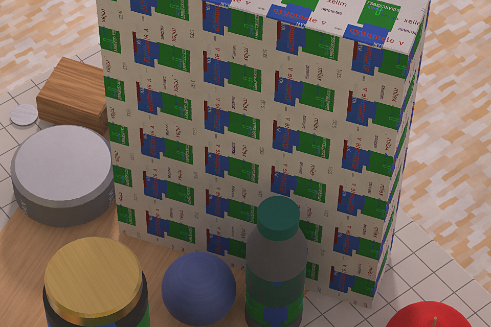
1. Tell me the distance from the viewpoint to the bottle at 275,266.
1025 mm
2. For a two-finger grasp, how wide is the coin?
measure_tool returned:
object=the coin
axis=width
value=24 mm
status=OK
24 mm
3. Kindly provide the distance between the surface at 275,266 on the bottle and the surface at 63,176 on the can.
218 mm
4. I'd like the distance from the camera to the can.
1153 mm
